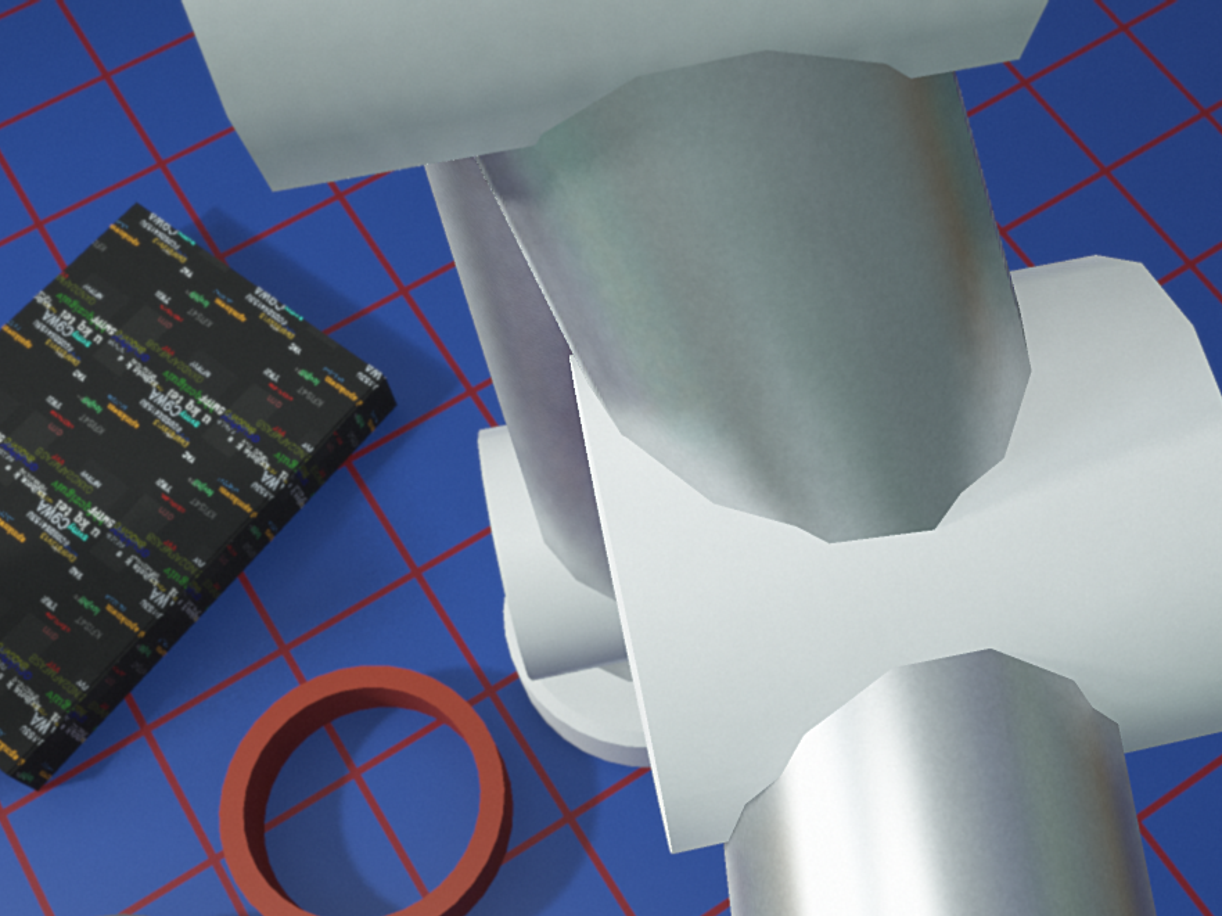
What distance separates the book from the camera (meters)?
0.511
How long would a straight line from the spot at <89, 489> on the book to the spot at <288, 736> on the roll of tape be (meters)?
0.116
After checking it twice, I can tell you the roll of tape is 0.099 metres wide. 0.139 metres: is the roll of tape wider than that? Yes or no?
no
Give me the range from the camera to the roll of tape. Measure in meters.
0.534
